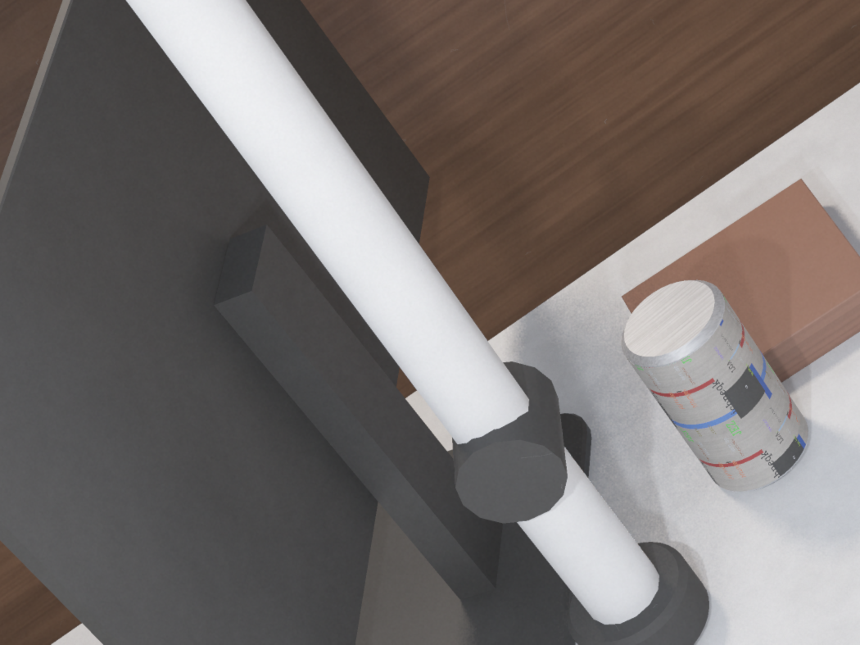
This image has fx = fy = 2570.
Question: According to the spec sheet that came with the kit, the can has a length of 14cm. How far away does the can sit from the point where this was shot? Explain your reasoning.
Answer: Real size = 14.0 cm (given)
Opposite edges: (653, 294), (777, 480)
Apparent size = sqrt((777 - 653)^2 + (480 - 294)^2) = 224 px
Depth = focal length * real size / apparent size = 2570 * 14.0 / 224 = 160.6 cm
